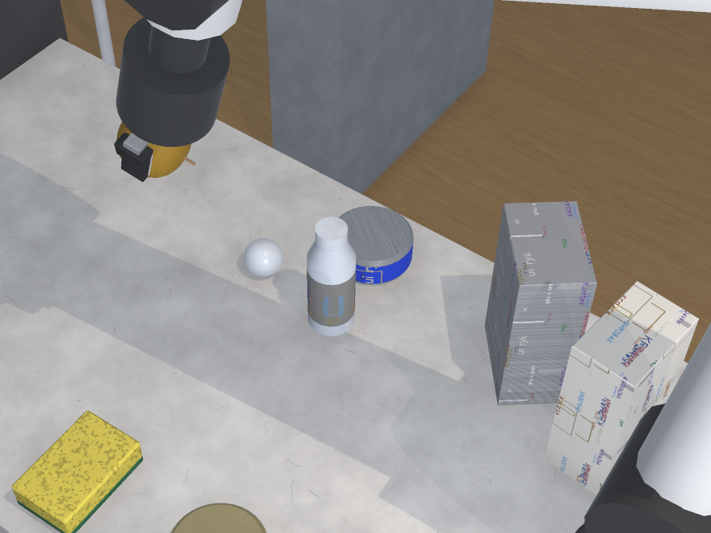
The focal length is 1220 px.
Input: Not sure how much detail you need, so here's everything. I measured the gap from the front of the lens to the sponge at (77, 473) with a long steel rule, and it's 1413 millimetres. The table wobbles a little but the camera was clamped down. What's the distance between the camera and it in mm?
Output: 1413 millimetres.
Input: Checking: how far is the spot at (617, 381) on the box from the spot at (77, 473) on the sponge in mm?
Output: 625 millimetres.
